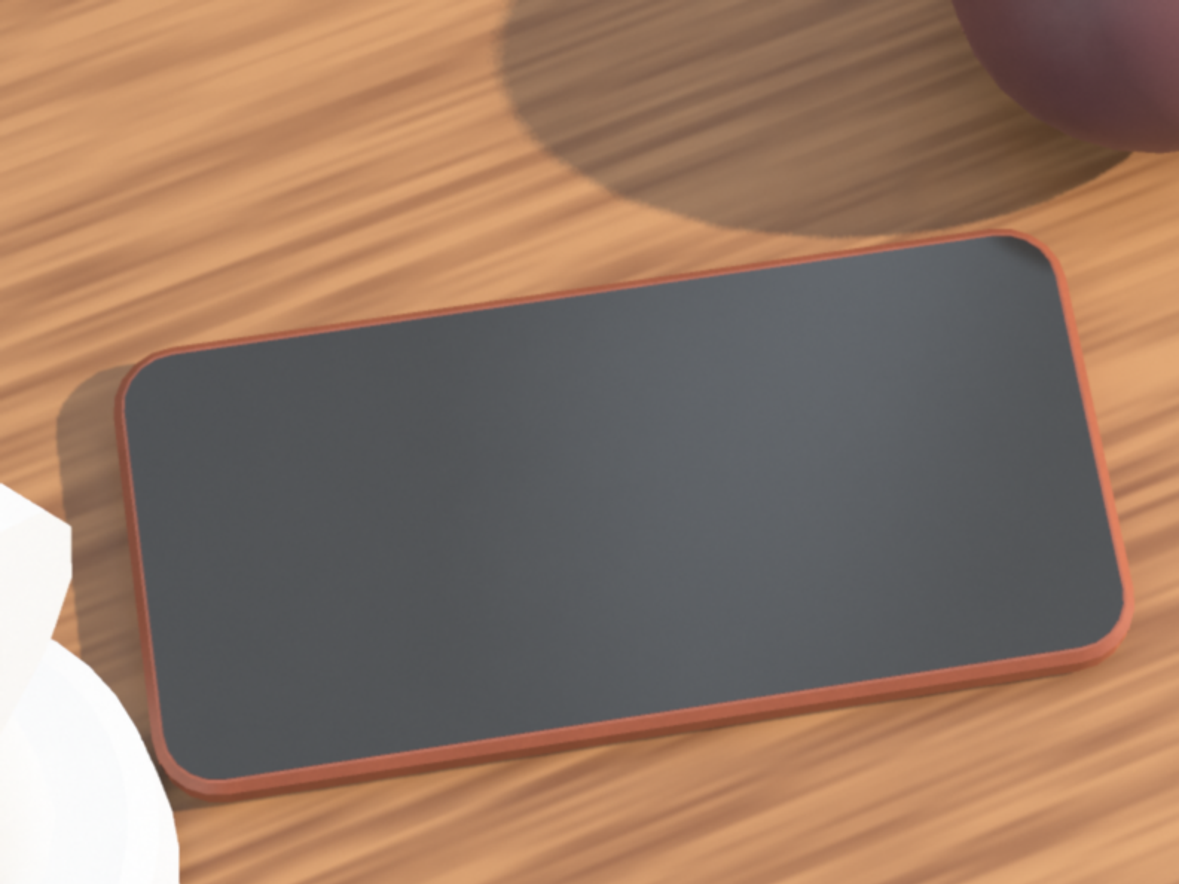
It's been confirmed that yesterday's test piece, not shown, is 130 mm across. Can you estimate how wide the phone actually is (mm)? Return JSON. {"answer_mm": 78}
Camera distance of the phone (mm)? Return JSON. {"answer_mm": 588}
